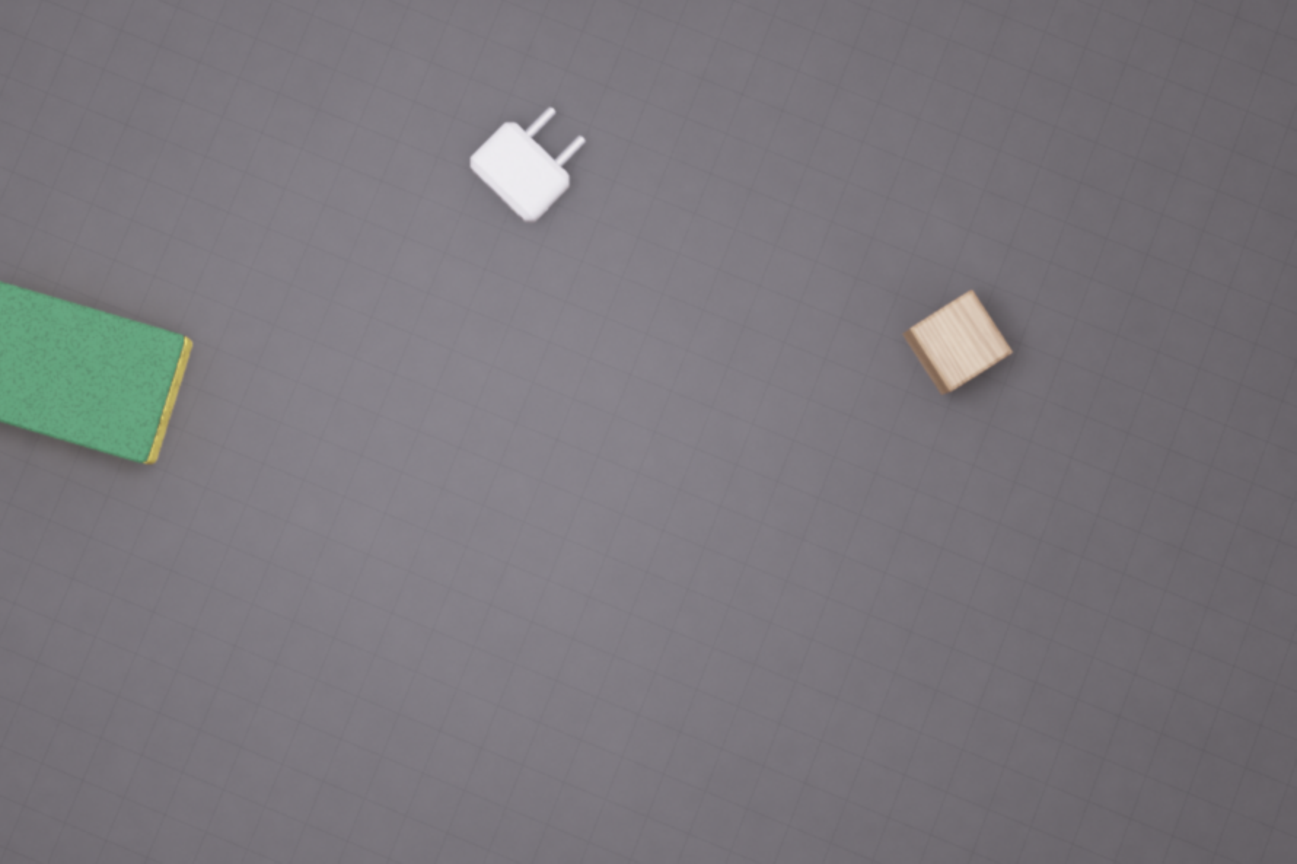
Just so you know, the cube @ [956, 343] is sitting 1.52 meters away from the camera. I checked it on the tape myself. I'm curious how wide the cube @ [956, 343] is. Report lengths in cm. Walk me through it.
Depth ≈ 152.0 cm (given)
Edge pixels: (923, 364), (992, 320)
Apparent size = √((992 - 923)² + (364 - 320)²) = 82 px
Focal length ≈ 2660 px
True size = depth × apparent size / focal length = 152.0 × 82 / 2660 = 4.7 cm
